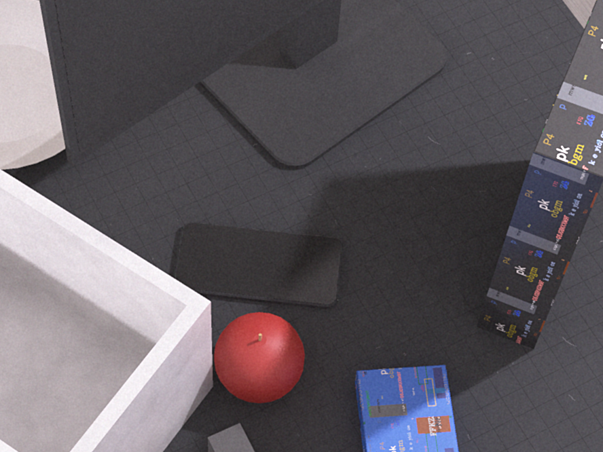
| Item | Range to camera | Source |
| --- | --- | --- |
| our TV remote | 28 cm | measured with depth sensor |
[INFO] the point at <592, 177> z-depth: 114.2 cm
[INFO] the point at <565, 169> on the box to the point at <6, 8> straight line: 65.7 cm
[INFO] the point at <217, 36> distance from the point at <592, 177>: 38.3 cm
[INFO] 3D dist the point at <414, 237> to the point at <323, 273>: 9.8 cm
